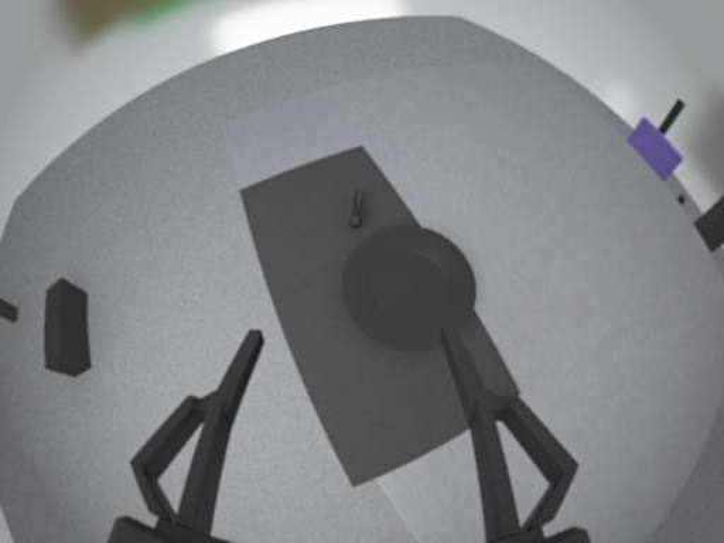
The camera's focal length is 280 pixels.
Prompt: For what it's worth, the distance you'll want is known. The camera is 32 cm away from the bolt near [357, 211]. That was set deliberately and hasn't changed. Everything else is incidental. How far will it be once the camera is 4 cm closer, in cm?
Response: That would be 28 cm.

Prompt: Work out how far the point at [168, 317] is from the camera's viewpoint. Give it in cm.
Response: 93.7 cm.

